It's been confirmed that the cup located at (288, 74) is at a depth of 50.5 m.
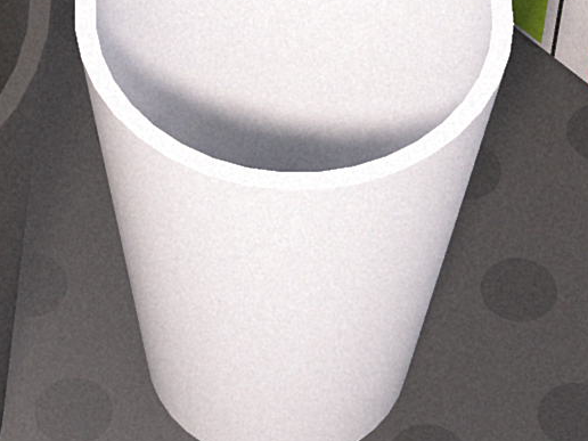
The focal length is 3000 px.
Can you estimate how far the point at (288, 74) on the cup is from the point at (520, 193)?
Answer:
About 6.5 cm
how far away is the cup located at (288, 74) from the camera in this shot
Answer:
50.5 m can't be right. It looks like about 50.5 cm.
